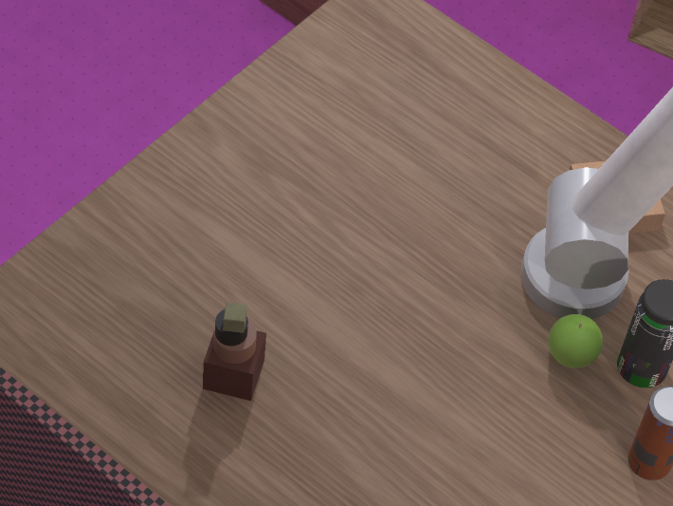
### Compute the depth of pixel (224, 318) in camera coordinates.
214 cm or so.

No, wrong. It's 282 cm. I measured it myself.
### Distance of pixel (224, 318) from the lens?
The stated value is 282 cm.

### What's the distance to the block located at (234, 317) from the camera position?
282 cm from the camera.

